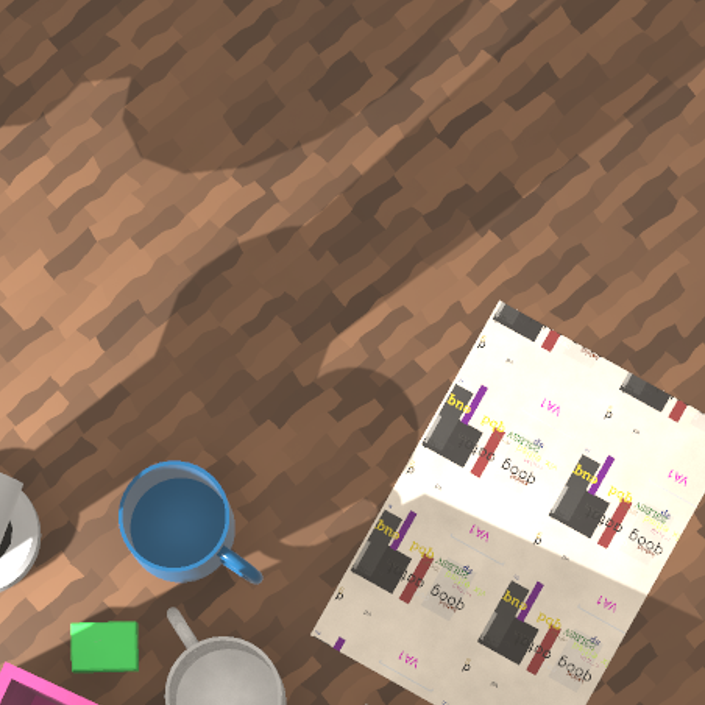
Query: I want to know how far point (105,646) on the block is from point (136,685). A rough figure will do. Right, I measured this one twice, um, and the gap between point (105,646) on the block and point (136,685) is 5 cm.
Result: 5 cm
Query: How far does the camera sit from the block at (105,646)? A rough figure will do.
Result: 398 cm
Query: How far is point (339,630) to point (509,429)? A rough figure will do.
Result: 22 cm
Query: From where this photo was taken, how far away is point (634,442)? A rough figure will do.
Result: 402 cm
